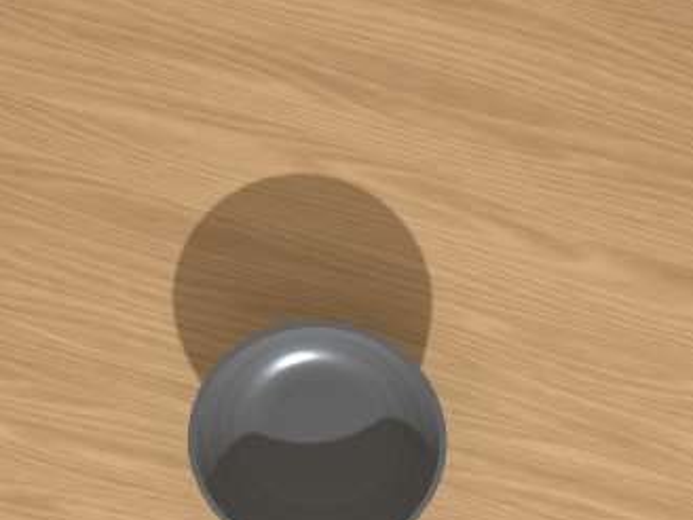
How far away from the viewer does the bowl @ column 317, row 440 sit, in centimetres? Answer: 35
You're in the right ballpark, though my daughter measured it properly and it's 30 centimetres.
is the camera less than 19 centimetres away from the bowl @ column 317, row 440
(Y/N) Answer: N.
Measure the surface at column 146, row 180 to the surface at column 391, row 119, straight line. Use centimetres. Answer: 9
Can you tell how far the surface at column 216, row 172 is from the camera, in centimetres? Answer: 29
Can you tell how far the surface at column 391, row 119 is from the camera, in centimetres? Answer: 28
